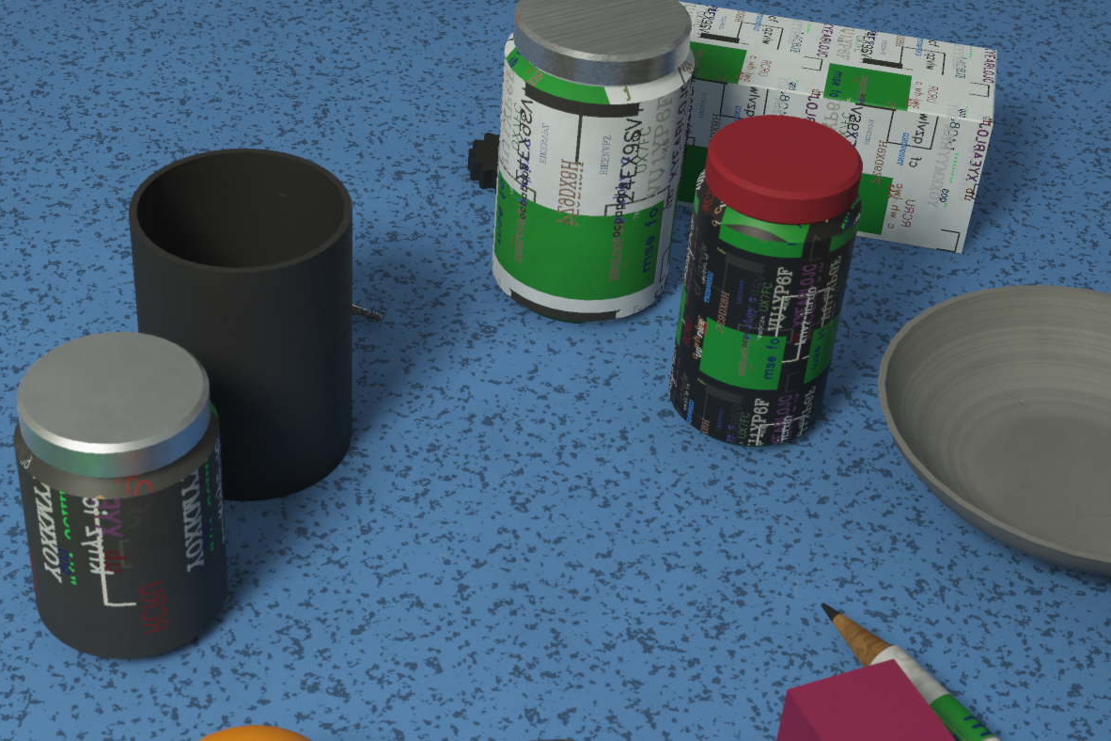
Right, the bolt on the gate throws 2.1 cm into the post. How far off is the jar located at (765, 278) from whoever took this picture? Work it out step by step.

Actual size: about 6.4 cm
Edges: (685, 269), (844, 292)
Apparent size = sqrt((844 - 685)^2 + (292 - 269)^2) = 161 px
Focal length: about 1920 px
Depth = focal length * actual size / apparent size = 1920 * 6.4 / 161 = 76.3 cm
